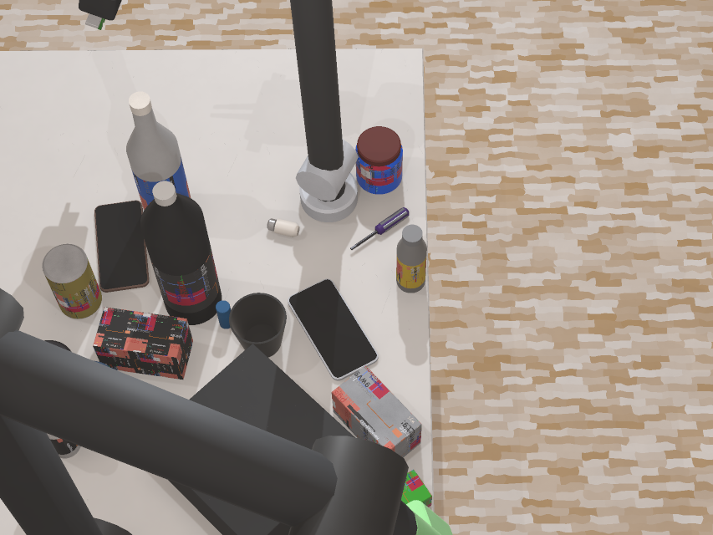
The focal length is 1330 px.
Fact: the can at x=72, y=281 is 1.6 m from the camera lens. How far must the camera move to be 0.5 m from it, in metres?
1.1 m
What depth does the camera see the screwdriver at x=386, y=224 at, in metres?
1.73 m
